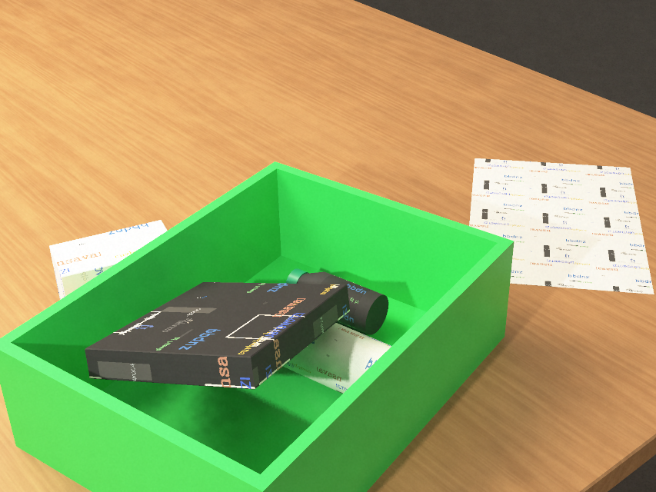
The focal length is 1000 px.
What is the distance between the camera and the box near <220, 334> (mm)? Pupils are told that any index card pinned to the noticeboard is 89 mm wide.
The camera sees the box near <220, 334> at a depth of 857 mm.
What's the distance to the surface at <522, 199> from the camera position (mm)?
The surface at <522, 199> has a depth from the camera of 1295 mm.
